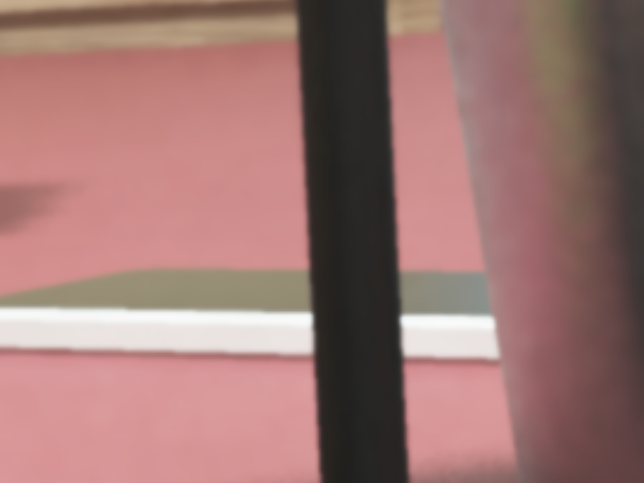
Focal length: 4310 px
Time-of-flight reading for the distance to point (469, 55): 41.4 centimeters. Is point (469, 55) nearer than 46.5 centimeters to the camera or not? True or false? True
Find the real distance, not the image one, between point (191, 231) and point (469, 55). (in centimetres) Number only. 31.9
